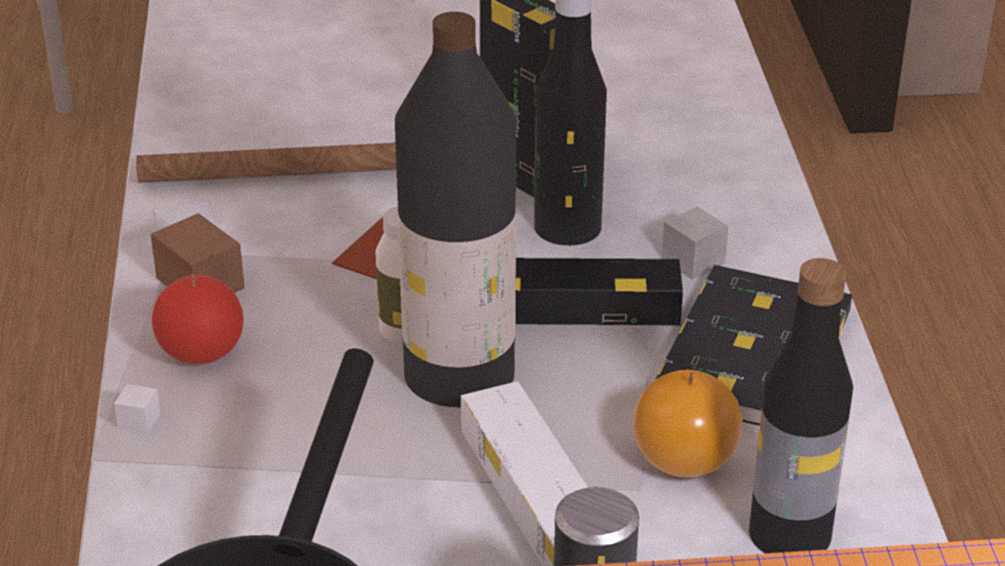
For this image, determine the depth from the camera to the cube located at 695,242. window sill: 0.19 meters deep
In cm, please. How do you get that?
Actual size ≈ 5.4 cm
Opposite edges: (662, 240), (726, 244)
Size in the image = √((726 − 662)² + (244 − 240)²) = 64 px
Focal length ≈ 1910 px
Distance from the camera = focal length × actual size / size in the image = 1910 × 5.4 / 64 = 161.2 cm
